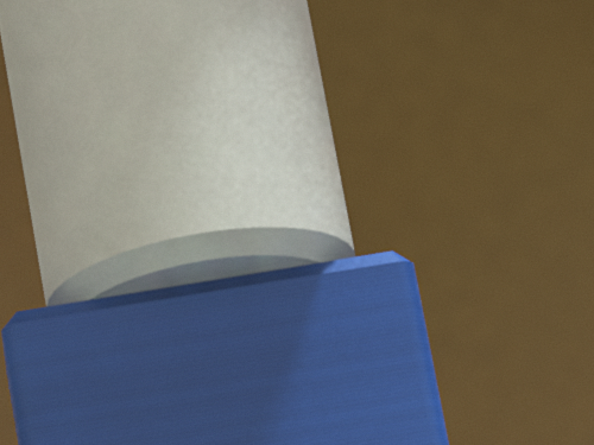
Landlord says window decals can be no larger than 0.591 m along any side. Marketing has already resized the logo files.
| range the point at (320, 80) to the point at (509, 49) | 0.32 m |
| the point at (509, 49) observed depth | 1.008 m |
